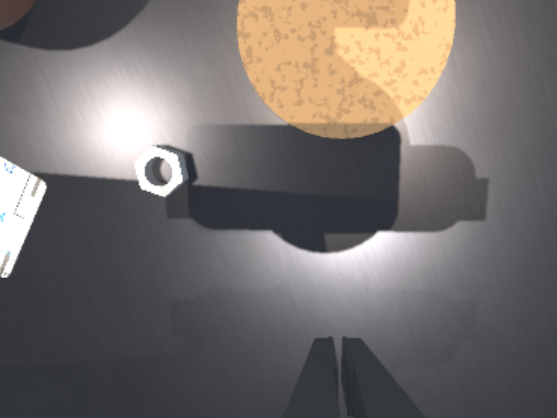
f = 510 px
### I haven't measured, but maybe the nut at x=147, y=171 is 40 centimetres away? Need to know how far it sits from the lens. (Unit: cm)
22.9 centimetres

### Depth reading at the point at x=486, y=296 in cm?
23.1 centimetres

